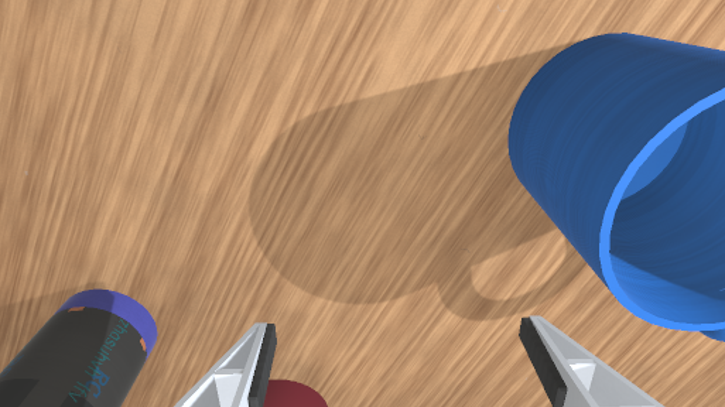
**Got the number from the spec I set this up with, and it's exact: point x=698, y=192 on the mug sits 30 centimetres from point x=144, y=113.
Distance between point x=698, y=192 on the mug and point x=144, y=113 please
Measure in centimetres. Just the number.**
30

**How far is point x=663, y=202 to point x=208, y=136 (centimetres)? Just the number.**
26

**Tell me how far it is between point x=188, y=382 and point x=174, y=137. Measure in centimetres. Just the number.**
19

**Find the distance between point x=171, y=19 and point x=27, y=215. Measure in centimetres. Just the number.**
15

